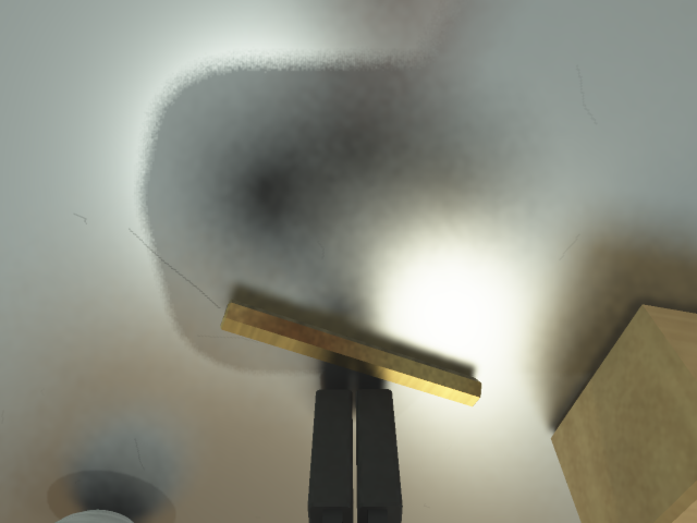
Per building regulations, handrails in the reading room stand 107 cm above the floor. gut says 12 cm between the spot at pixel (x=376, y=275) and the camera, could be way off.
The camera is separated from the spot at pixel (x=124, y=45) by 9 cm.
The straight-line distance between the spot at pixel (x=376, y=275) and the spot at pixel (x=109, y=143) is 6 cm.
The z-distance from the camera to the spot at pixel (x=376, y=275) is 11 cm.
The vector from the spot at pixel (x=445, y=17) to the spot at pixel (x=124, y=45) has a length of 5 cm.
